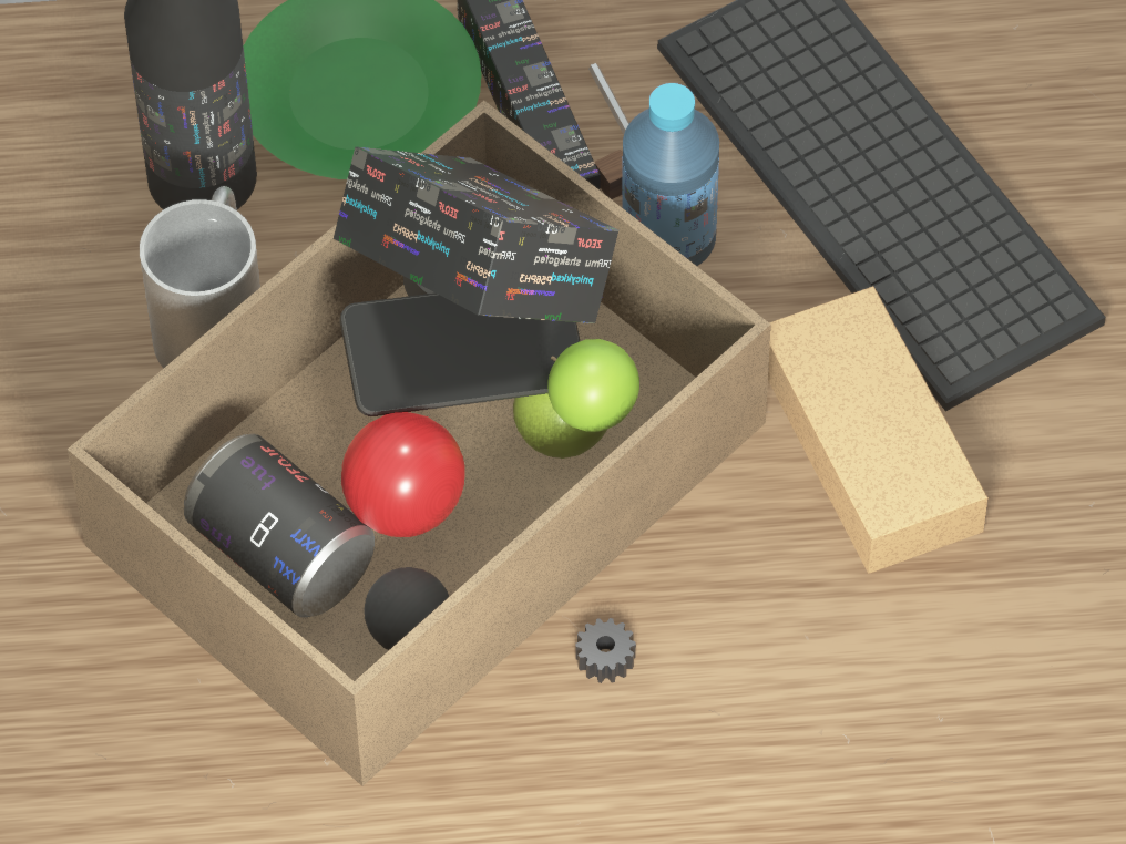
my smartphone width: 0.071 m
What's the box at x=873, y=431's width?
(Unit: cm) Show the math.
Distance ≈ 311.0 cm
Edges: (810, 461), (933, 397)
Size in pixels = √((933 - 810)² + (461 - 397)²) = 139 px
Focal length ≈ 4710 px
True size = distance × size in pixels / focal length = 311.0 × 139 / 4710 = 9.2 cm
